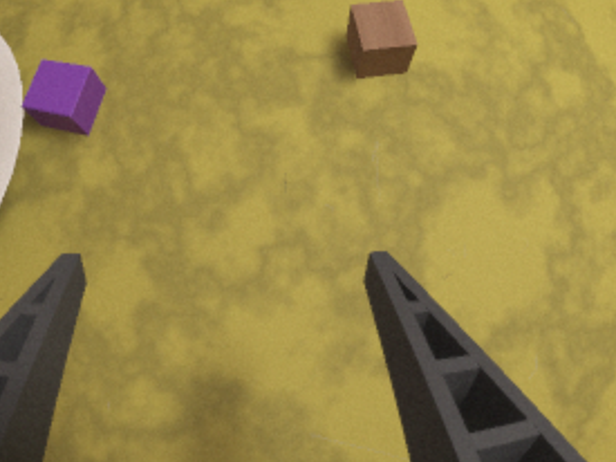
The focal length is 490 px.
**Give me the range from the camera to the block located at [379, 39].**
Approximately 8.5 inches.

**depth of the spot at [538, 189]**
Approximately 9.1 inches.

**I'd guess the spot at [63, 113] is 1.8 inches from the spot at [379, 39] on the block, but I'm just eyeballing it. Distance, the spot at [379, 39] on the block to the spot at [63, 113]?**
Approximately 6 inches.

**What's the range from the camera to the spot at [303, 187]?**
Approximately 9 inches.

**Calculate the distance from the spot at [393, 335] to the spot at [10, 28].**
Approximately 11.1 inches.

